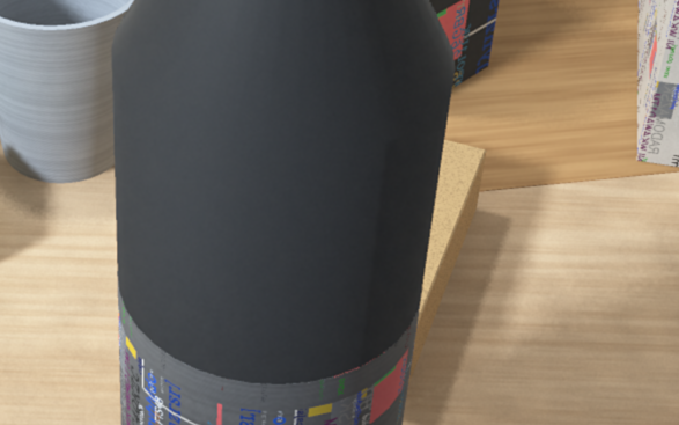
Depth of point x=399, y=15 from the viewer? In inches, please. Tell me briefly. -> Roughly 14.2 in.
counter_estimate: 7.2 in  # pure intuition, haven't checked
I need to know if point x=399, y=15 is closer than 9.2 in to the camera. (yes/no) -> no
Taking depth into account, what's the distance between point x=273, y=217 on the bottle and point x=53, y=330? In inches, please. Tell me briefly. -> Roughly 11.2 in in a straight line.
